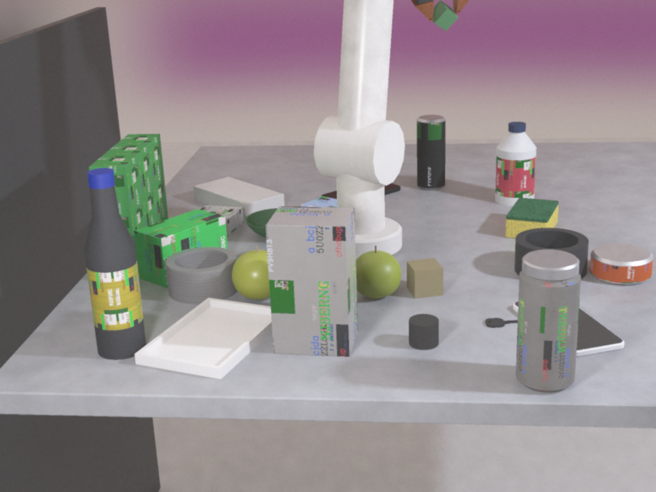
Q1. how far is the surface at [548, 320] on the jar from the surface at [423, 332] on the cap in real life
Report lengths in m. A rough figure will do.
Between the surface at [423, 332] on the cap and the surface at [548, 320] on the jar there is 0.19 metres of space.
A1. 0.19 metres

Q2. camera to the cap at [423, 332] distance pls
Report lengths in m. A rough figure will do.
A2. approximately 1.2 metres

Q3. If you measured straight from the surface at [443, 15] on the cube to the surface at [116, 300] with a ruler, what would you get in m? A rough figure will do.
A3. approximately 0.81 metres

